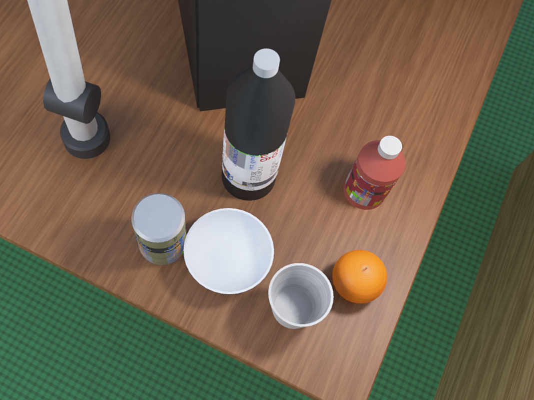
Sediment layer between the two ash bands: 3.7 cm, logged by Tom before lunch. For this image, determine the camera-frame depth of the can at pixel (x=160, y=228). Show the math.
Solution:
Physical span: about 7.0 cm
Edges: (135, 235), (185, 221)
Apparent span = sqrt((185 - 135)^2 + (235 - 221)^2) = 52 px
Focal length: about 610 px
Depth = focal length * physical span / apparent span = 610 * 7.0 / 52 = 82.1 cm
